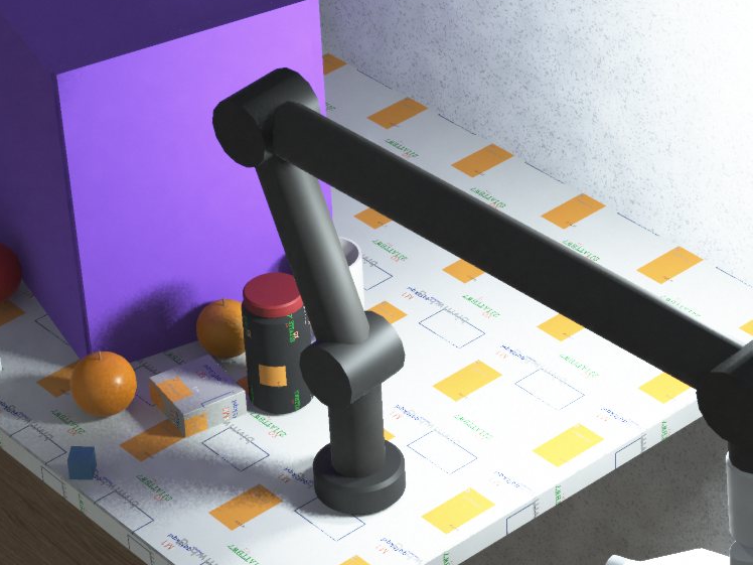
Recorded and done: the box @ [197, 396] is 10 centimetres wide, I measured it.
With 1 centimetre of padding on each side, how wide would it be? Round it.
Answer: 12 centimetres.
